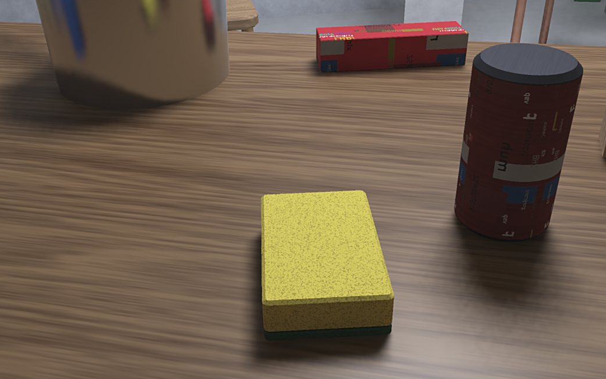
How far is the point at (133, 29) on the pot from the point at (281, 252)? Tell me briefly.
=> Estimated: 0.321 meters.
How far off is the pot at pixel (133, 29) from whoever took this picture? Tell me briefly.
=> Roughly 0.593 meters from the viewpoint.
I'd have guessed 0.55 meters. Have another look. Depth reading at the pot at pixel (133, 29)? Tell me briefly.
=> 0.593 meters from the camera.
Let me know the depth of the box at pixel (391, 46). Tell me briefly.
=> Close to 0.703 meters.
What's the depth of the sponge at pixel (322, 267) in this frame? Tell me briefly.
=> Roughly 0.369 meters.
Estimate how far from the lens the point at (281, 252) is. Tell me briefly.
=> 0.382 meters from the camera.
